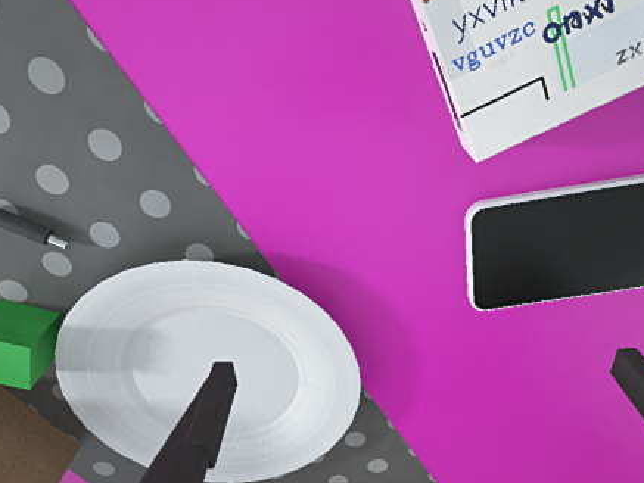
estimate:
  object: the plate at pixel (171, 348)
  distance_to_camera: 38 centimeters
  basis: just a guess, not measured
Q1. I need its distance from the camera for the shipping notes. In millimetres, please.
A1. 320

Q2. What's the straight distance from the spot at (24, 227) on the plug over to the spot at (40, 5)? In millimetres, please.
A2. 115

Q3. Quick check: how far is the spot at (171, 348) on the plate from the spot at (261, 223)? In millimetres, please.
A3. 113

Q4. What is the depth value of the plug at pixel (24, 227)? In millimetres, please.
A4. 277

